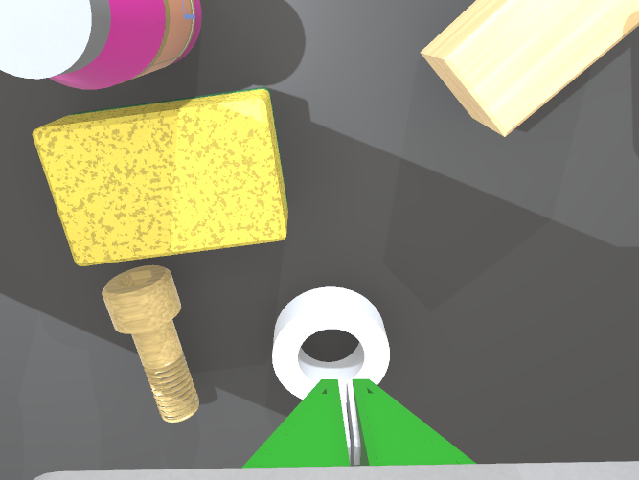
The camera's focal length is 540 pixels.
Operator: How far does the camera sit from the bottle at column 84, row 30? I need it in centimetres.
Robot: About 12 centimeters
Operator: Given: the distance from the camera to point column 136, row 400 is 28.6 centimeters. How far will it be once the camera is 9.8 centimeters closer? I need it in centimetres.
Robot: 18.8 centimeters
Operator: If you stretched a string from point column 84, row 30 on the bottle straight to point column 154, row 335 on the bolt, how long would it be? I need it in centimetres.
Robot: About 15.4 centimeters
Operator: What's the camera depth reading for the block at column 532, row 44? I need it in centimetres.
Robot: About 18.2 centimeters
